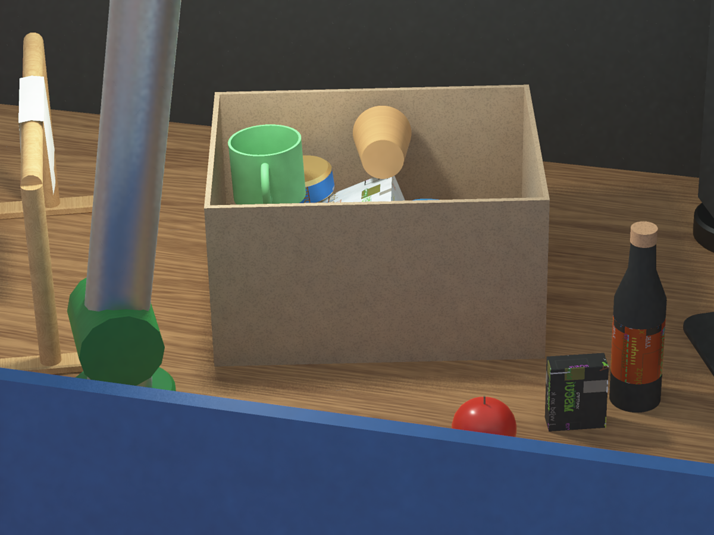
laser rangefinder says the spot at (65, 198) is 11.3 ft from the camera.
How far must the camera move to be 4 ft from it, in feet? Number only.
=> 7.3
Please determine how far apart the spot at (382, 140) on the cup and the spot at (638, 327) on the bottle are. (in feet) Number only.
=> 1.6
